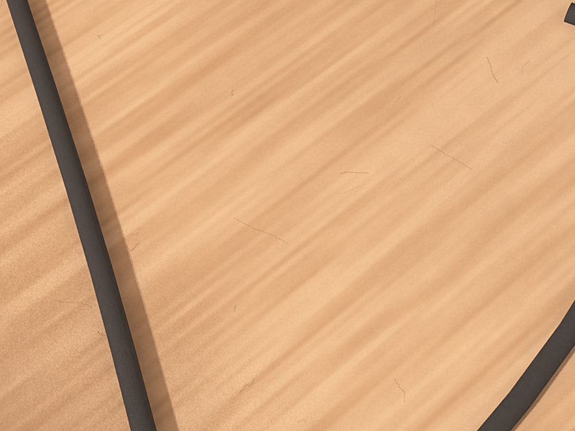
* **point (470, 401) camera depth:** 0.31 meters
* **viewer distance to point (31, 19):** 0.38 meters
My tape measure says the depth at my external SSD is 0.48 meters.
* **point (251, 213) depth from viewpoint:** 0.35 meters
